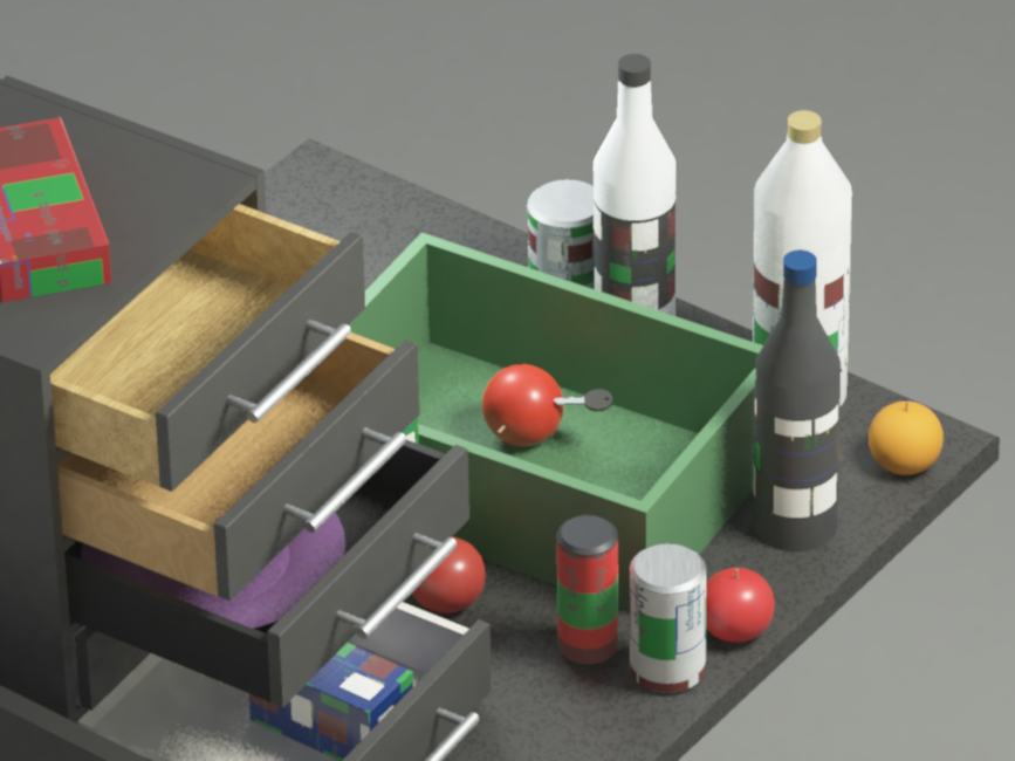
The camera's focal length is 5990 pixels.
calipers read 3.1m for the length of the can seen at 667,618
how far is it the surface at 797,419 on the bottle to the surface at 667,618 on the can 0.24m
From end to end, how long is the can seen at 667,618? About 0.13m, going by the photo. Is 3.1m a typo?
